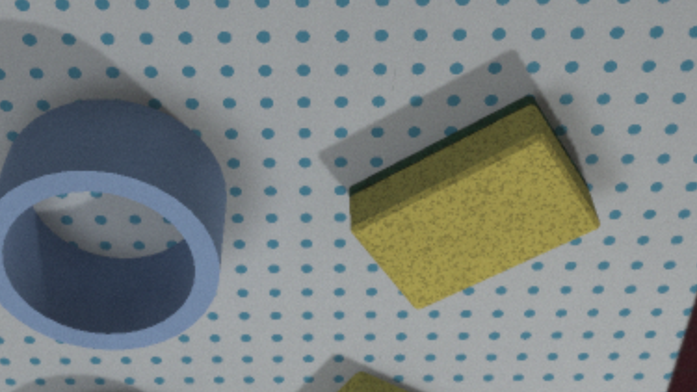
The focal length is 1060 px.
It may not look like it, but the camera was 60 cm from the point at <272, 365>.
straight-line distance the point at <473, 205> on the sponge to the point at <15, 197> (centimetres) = 20.4
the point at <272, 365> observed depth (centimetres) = 60
